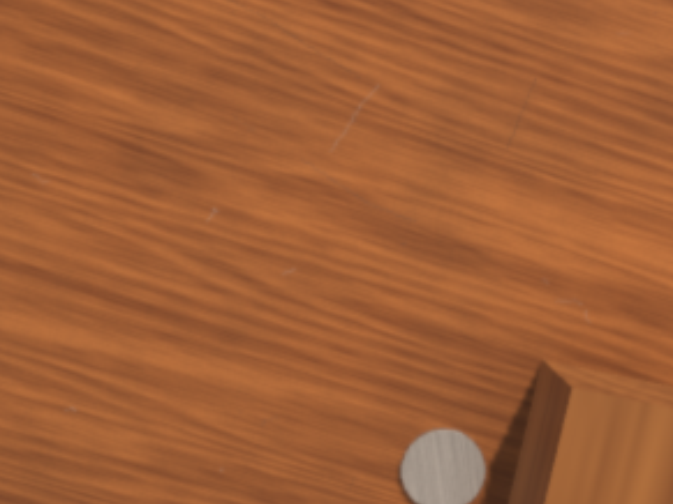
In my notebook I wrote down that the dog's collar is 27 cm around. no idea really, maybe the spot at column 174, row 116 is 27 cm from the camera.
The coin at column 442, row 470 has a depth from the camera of 24.1 cm.
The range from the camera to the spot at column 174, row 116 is 23.6 cm.
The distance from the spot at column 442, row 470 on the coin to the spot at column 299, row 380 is 3.9 cm.
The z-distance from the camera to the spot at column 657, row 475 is 21.3 cm.
